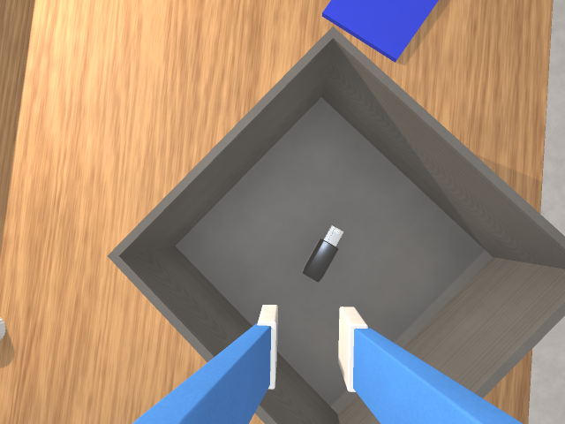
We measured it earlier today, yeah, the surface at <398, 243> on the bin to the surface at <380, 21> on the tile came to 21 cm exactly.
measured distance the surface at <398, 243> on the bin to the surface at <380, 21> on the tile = 21 cm.
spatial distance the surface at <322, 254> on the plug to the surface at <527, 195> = 19.7 cm.
